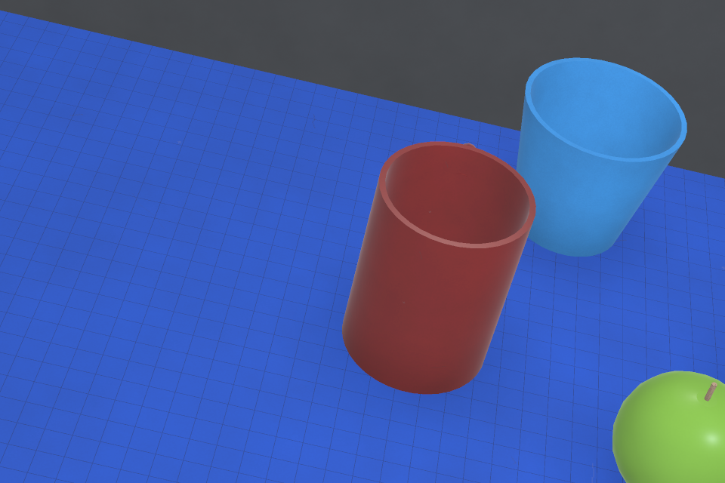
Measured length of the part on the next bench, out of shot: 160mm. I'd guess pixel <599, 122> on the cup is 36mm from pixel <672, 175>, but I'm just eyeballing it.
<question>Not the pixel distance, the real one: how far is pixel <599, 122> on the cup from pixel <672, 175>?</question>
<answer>81mm</answer>
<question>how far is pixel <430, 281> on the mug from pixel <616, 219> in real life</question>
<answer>170mm</answer>
